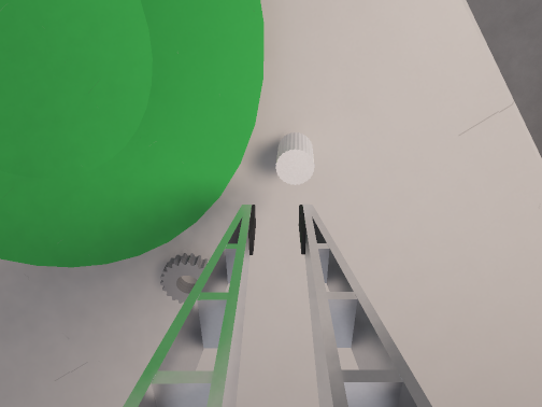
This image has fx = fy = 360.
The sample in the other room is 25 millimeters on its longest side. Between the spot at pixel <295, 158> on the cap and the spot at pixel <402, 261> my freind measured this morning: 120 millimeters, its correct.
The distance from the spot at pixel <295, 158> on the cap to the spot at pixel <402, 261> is 120 millimeters.
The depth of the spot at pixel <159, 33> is 186 millimeters.
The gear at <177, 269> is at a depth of 258 millimeters.
